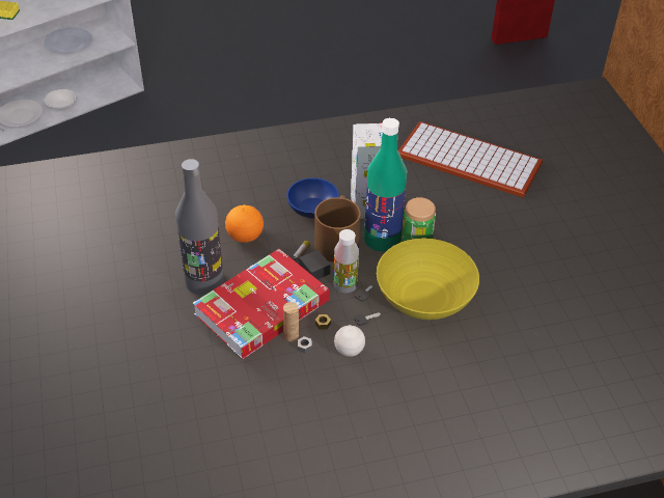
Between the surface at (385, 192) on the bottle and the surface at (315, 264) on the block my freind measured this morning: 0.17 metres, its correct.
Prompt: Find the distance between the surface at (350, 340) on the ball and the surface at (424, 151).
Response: 0.51 metres.

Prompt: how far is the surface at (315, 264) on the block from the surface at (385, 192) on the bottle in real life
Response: 0.17 metres.

